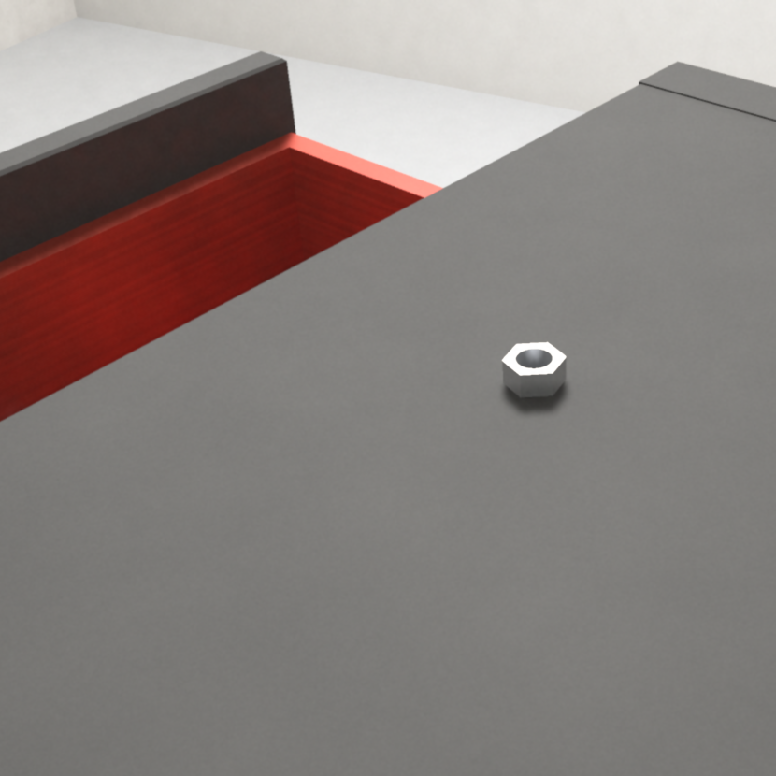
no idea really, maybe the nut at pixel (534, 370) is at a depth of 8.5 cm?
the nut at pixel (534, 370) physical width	1.1 cm
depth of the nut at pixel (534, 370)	23.4 cm
